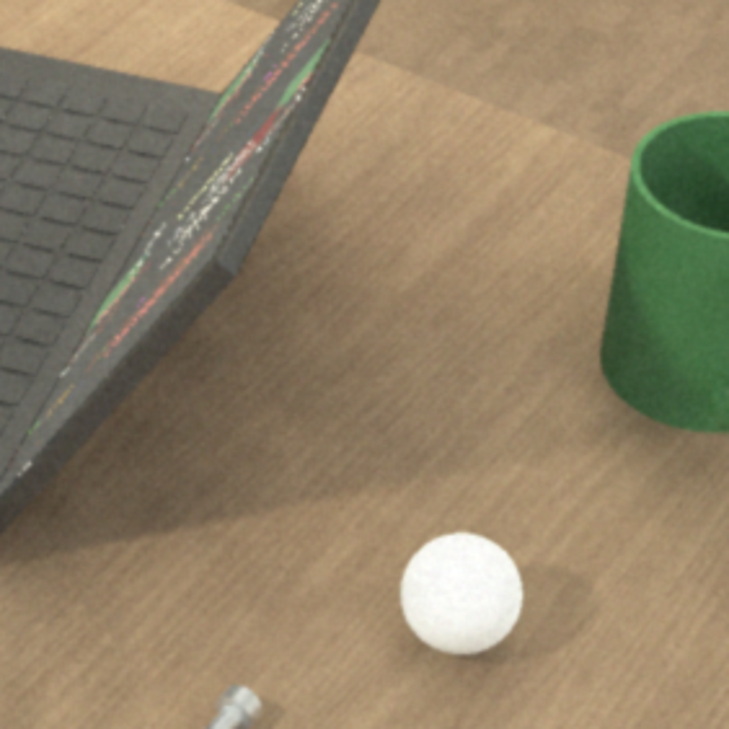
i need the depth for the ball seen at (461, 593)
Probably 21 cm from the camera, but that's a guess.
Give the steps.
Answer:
True size ≈ 4.2 cm
Endpoints: (401, 594), (520, 594)
Size in pixels = 520 - 401 = 119 px
Focal length ≈ 2600 px
Depth = focal length × true size / size in pixels = 2600 × 4.2 / 119 = 91.8 cm
